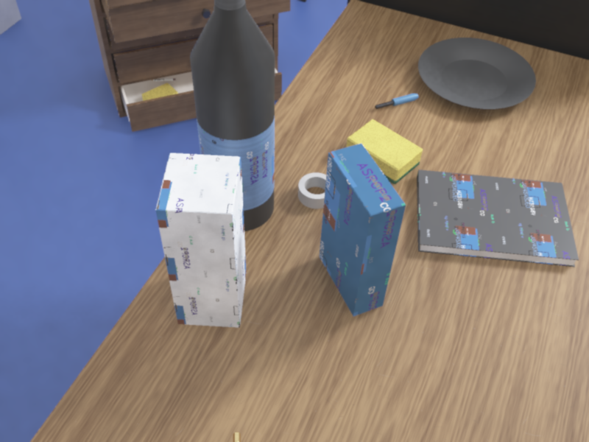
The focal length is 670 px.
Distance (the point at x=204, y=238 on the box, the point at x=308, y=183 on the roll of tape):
28.4 centimeters.
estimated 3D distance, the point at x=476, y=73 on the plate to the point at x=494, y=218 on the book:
31.8 centimeters.
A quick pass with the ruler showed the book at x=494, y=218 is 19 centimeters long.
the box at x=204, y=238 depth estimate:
62.5 centimeters.
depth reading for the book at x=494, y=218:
83.9 centimeters.
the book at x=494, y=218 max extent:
19 centimeters.
